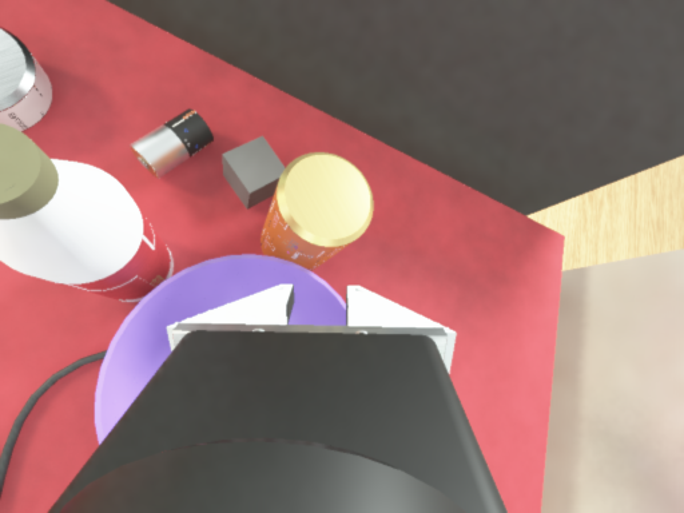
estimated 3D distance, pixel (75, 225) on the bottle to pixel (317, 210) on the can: 12 cm
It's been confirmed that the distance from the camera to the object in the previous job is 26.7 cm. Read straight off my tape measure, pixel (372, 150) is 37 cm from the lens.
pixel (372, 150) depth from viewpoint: 37 cm
